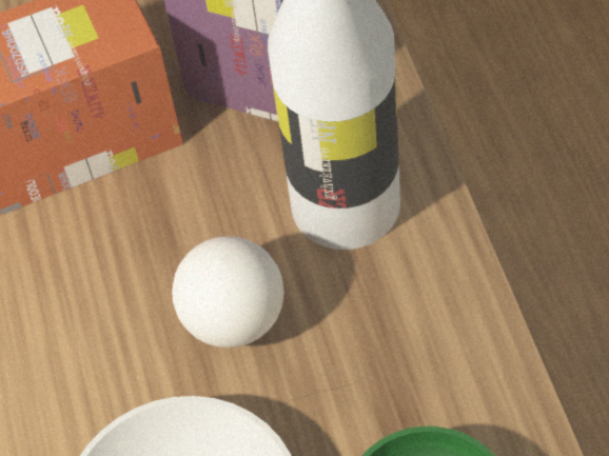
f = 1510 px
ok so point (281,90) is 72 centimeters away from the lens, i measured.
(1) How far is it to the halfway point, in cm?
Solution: 36 cm
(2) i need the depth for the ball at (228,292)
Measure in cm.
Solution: 74.6 cm
